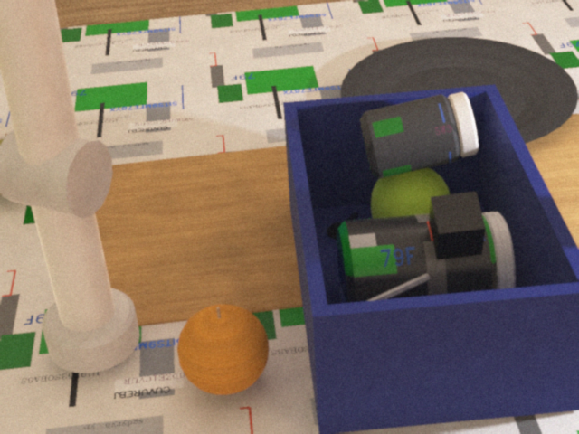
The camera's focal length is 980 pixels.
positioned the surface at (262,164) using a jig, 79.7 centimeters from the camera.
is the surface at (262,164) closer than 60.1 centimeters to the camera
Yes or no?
No.
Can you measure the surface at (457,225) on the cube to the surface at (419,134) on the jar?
~9 centimeters.
